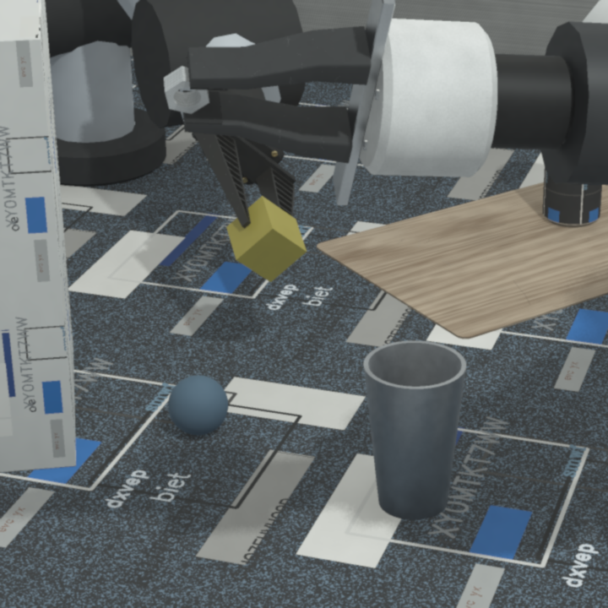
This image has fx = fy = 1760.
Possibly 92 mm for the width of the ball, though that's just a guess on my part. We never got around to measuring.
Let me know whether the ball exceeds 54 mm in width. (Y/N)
N
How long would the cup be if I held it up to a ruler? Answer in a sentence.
The true length of the cup, not its pixel size, is 118 mm.
